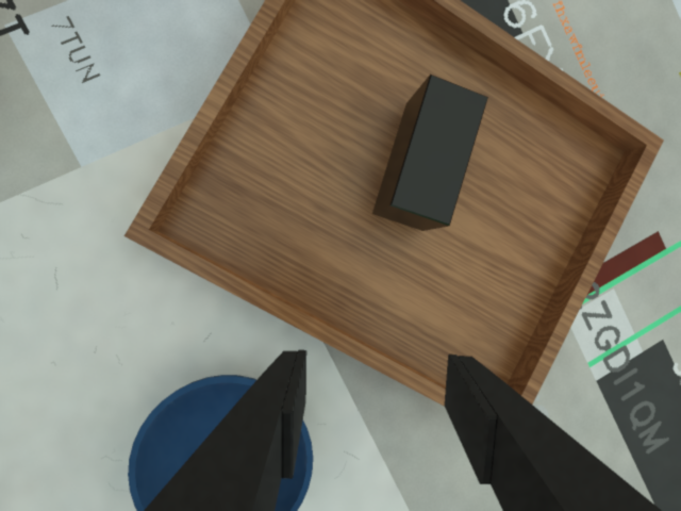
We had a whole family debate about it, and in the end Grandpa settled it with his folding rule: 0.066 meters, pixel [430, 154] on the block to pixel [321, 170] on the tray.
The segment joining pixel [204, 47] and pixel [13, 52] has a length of 0.1 meters.
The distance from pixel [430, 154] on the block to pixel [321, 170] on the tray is 0.066 meters.
